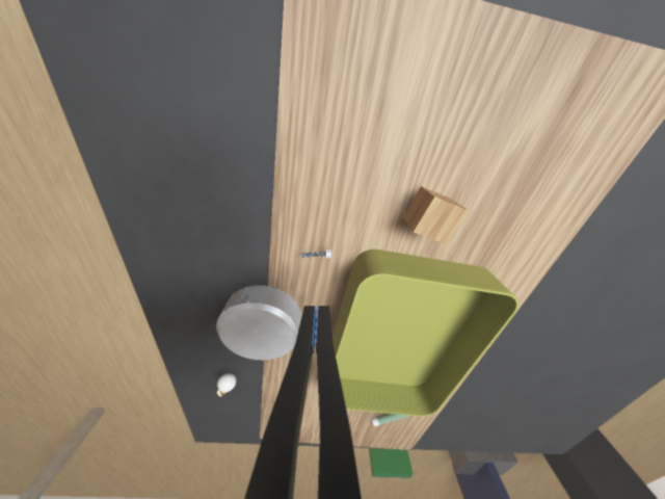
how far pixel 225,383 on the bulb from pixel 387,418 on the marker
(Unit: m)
around 0.257 metres
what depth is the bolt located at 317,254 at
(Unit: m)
around 0.229 metres
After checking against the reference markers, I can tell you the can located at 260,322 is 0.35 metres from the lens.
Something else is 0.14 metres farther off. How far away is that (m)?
0.49 metres
